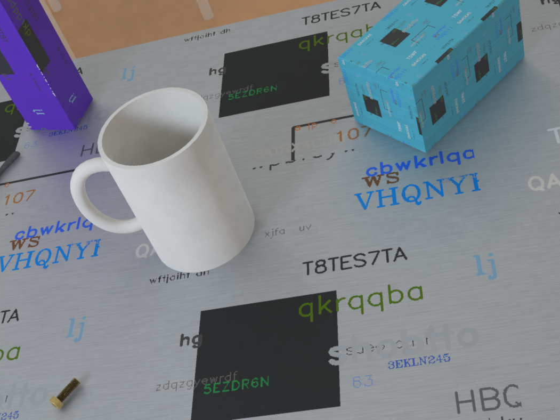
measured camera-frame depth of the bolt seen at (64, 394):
0.586 m
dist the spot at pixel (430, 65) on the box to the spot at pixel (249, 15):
1.812 m
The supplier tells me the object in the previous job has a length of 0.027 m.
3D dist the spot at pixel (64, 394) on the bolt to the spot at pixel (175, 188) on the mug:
0.153 m
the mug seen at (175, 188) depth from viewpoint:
0.576 m
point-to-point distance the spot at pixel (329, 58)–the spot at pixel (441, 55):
0.155 m
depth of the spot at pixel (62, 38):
2.305 m
